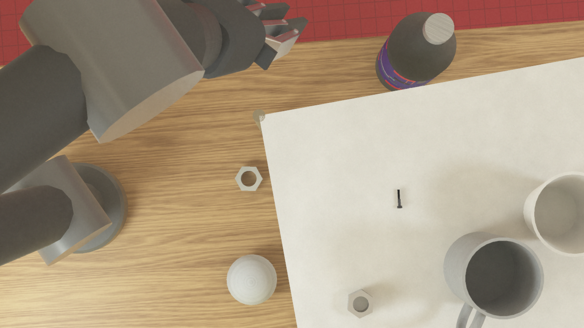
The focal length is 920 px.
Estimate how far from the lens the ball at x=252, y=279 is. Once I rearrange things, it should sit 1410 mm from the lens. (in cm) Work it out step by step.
Physical size: about 6.4 cm
Edge pixels: (234, 262), (269, 297)
Size in the image = sqrt((269 - 234)^2 + (297 - 262)^2) = 49 px
Depth = focal length * physical size / size in the image = 920 * 6.4 / 49 = 120.2 cm
